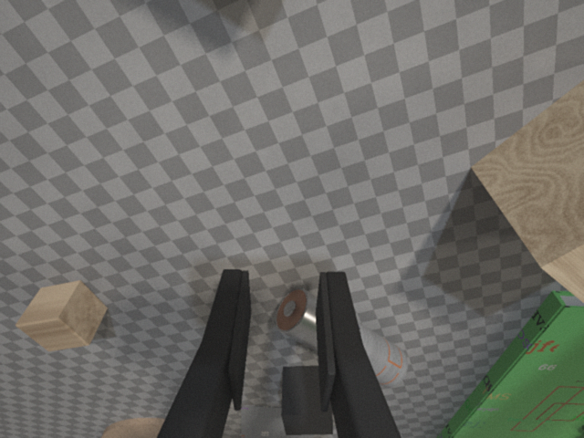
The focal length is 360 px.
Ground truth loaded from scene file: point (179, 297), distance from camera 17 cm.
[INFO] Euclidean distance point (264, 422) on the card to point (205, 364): 19.6 cm
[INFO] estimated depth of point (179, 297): 17 cm
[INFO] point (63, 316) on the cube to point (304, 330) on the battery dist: 9.9 cm
